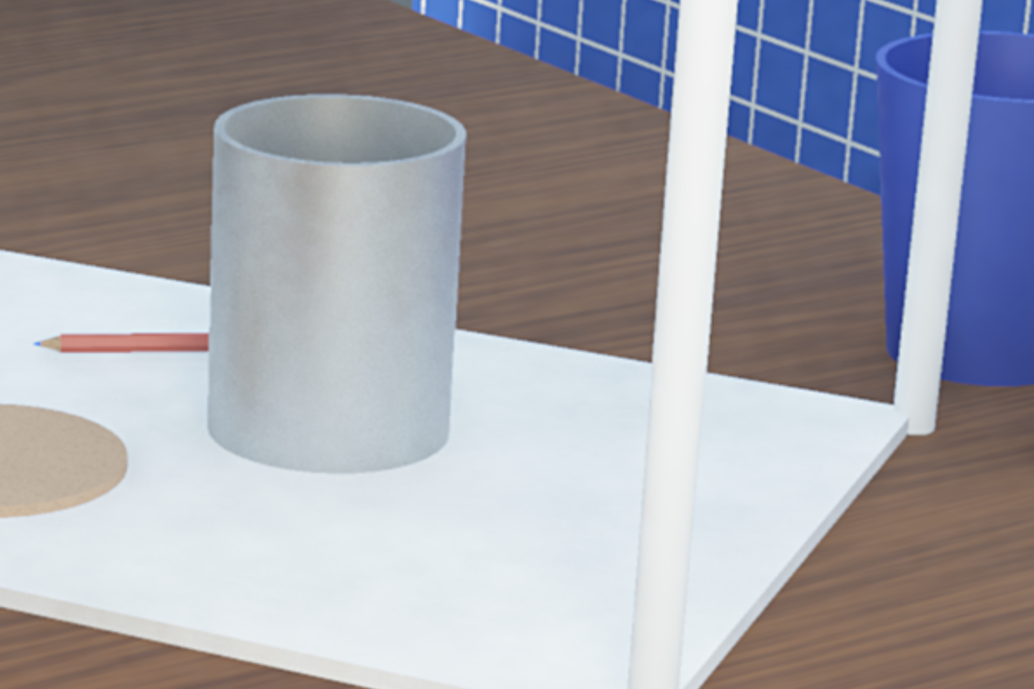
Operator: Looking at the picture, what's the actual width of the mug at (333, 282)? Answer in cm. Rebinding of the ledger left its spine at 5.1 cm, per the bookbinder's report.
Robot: About 7.8 cm across.
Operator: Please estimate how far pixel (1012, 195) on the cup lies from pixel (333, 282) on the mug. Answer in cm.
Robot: approx 25.3 cm
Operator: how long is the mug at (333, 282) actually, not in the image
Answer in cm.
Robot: Looks like 12.9 cm.
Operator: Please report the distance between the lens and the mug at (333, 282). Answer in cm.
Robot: About 110.5 cm.
